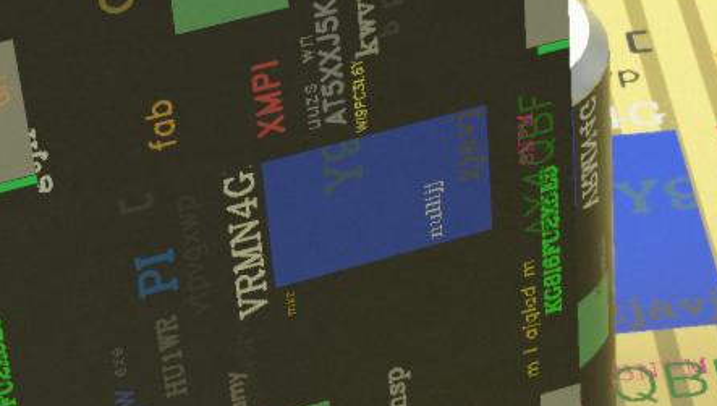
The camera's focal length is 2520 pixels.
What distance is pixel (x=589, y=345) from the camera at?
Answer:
52.9 cm.
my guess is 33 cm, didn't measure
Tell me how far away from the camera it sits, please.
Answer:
52.9 cm.
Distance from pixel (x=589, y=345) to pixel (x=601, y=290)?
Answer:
1.2 cm.
